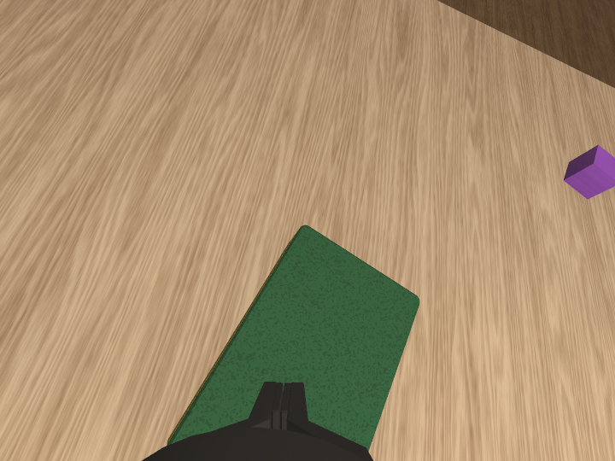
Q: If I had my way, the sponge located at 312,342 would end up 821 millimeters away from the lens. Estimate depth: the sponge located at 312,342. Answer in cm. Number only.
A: 16.6
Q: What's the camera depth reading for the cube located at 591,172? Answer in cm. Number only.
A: 29.7
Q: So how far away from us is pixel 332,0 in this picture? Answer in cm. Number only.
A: 31.1
